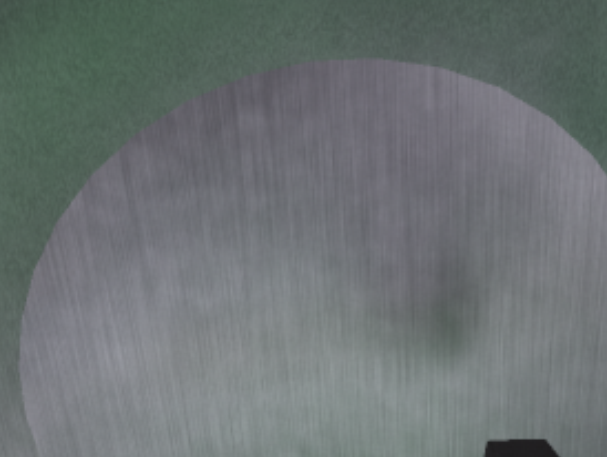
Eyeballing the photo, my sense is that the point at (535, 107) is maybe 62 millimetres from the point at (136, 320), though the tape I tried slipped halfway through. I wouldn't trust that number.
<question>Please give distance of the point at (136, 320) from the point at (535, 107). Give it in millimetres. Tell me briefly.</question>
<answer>Estimated: 63 millimetres.</answer>
